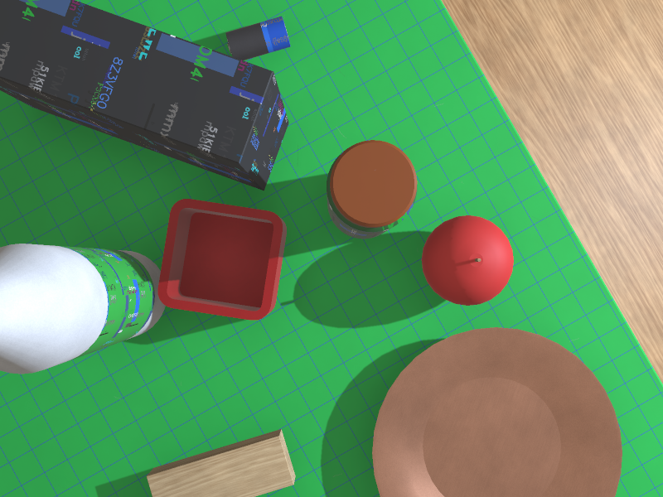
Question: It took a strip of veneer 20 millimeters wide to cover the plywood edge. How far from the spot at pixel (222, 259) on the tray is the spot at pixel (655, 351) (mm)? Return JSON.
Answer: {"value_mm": 1184}

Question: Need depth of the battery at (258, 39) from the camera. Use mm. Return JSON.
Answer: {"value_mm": 546}

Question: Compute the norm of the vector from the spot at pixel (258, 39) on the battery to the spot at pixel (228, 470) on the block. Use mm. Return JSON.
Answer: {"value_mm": 360}

